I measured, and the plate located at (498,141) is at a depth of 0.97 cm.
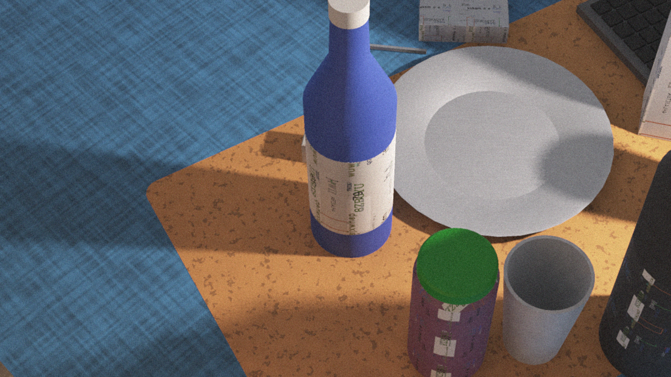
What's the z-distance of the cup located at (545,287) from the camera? 98 cm.
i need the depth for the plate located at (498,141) I think there's been a mix-up: it looks like 112.1 cm, not 0.97 cm.
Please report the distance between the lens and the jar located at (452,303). 86.5 cm.
